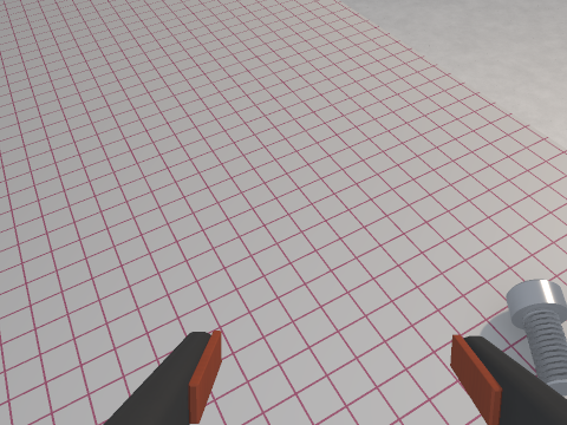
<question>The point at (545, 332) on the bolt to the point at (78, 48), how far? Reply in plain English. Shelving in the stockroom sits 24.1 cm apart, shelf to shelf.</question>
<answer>The vector from the point at (545, 332) on the bolt to the point at (78, 48) has a length of 55.3 cm.</answer>
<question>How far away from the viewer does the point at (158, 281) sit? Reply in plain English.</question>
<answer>The z-distance from the camera to the point at (158, 281) is 32.9 cm.</answer>
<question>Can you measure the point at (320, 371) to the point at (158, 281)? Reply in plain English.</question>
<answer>The distance from the point at (320, 371) to the point at (158, 281) is 12.7 cm.</answer>
